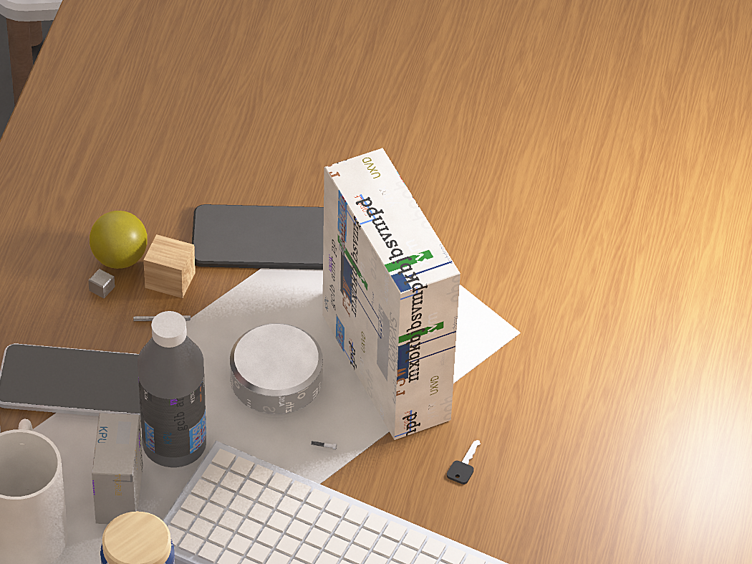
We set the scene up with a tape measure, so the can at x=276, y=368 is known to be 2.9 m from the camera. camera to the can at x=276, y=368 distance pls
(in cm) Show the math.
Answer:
Depth ~ 290.0 cm (given)
Answer: 290.0 cm
